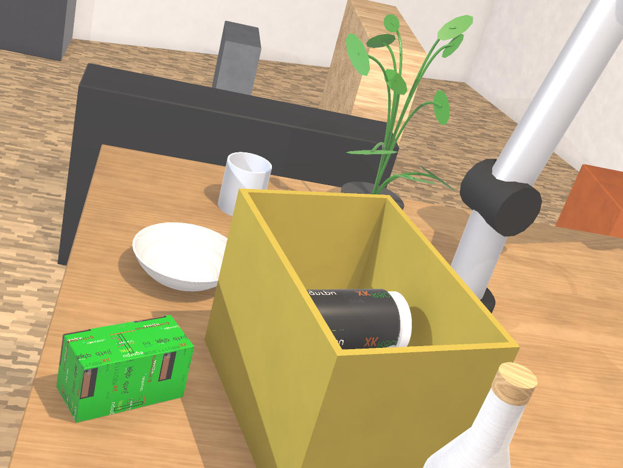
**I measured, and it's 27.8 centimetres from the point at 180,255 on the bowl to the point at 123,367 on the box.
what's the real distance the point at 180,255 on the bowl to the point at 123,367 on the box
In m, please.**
0.278

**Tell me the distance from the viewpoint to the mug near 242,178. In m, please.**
1.073

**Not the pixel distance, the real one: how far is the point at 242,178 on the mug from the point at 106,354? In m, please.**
0.409

